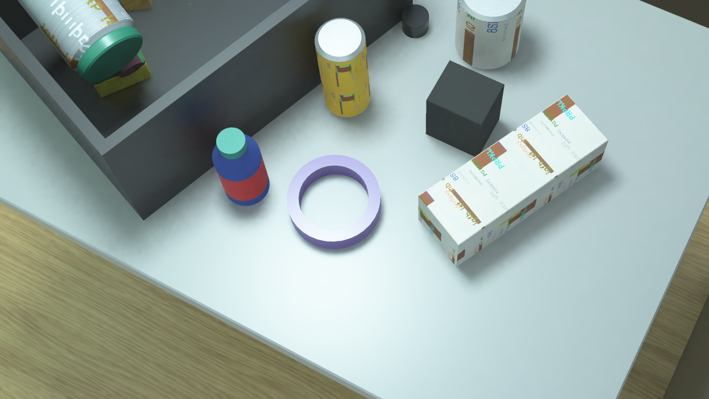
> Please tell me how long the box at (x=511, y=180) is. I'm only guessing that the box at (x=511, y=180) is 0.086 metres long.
0.207 metres
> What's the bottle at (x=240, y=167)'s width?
0.049 metres
